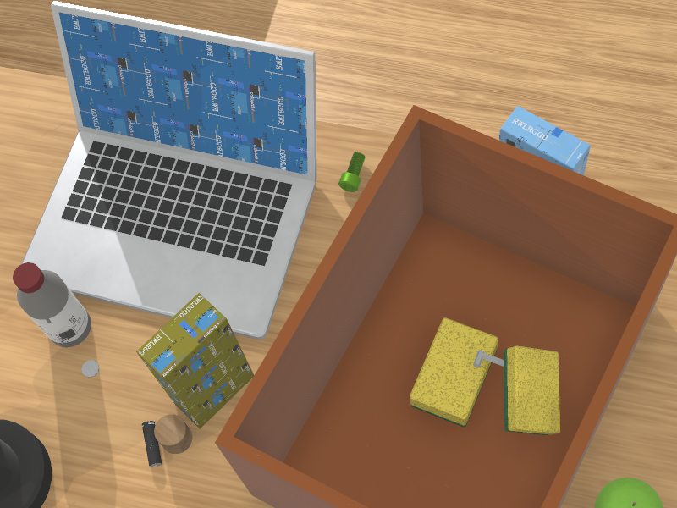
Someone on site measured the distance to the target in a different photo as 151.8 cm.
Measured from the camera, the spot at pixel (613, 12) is 229.5 cm away.
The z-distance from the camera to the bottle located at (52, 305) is 124.9 cm.
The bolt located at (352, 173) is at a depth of 138.1 cm.
